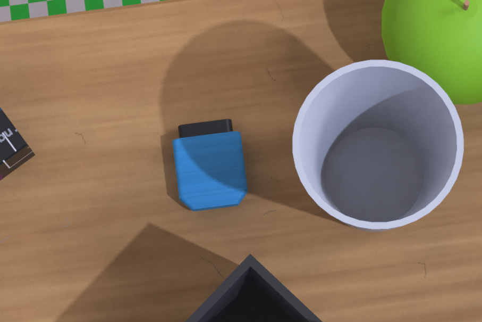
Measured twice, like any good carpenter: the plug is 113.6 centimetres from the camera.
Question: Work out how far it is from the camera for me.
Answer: The depth is 113.6 centimetres.

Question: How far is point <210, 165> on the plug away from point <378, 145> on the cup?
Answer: It comes to 8 centimetres.

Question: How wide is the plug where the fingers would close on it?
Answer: 3.2 centimetres wide.

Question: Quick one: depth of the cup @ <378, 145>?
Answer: The camera is 114.5 centimetres from the cup @ <378, 145>.

